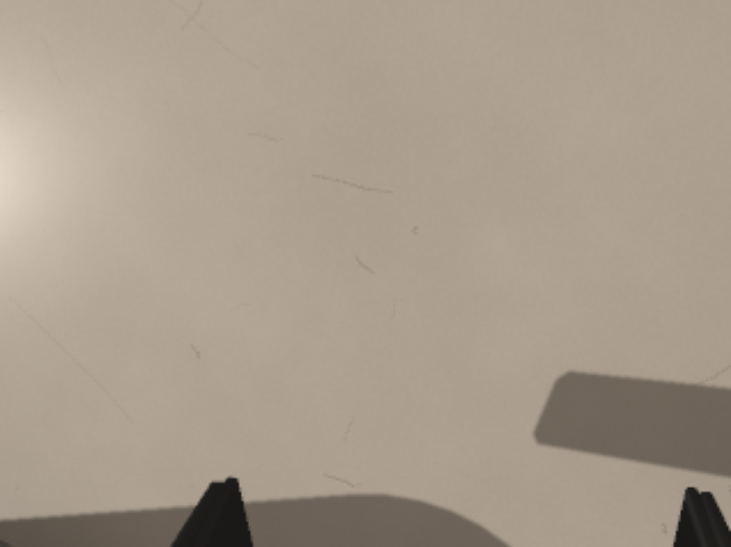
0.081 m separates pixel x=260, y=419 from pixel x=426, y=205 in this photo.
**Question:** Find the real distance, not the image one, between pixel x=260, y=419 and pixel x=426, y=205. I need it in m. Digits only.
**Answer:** 0.081

